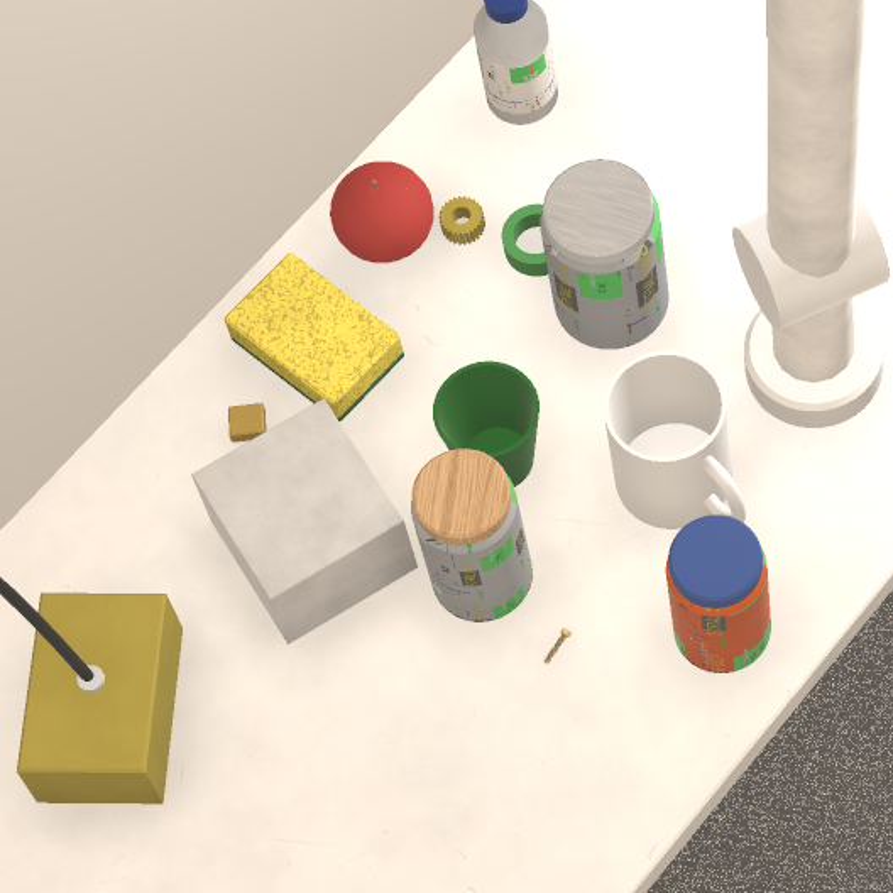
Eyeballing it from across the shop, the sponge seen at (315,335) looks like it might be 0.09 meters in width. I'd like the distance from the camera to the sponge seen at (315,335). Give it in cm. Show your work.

True size ~ 7.4 cm
Edges: (281, 378), (347, 294)
Size in the image = sqrt((347 - 281)**2 + (378 - 294)**2) = 107 px
Focal length ~ 3360 px
Depth = focal length * true size / size in the image = 3360 * 7.4 / 107 = 232.4 cm
